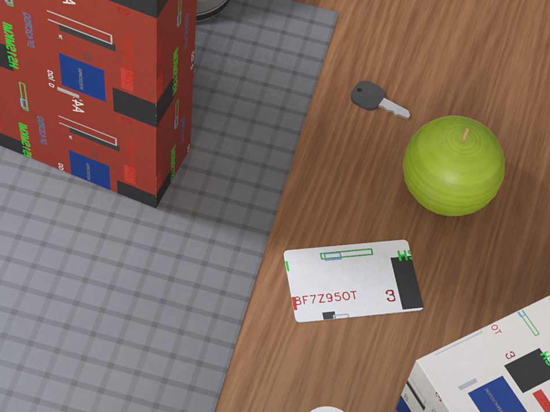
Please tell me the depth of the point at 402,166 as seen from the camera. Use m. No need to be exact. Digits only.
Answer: 0.85
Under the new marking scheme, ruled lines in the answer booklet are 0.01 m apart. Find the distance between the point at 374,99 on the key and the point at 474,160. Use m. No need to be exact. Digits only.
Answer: 0.12
